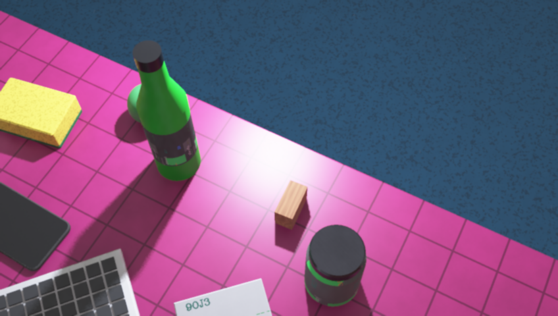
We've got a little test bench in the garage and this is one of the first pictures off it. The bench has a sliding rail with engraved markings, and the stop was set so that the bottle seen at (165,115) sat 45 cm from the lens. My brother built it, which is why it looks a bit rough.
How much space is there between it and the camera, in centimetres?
45 centimetres
